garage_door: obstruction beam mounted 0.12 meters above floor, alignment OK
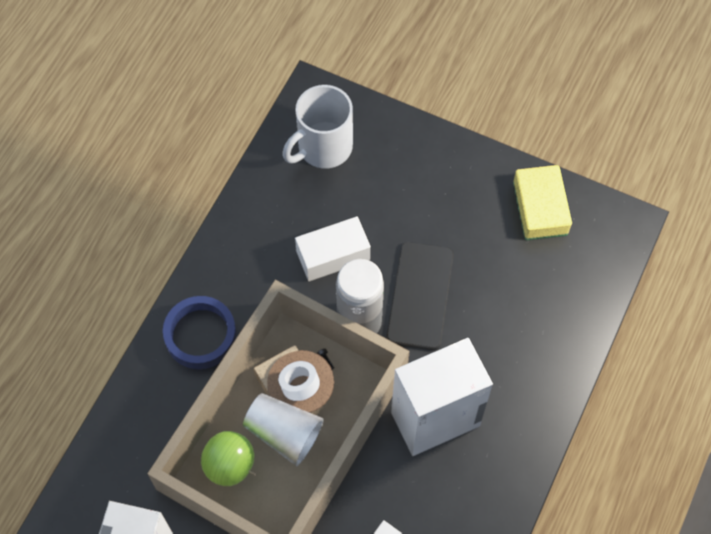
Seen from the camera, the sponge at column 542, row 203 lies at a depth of 1.7 meters.
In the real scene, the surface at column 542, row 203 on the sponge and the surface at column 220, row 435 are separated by 0.5 meters, point to point.
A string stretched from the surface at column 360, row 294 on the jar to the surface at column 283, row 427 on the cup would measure 0.2 meters.
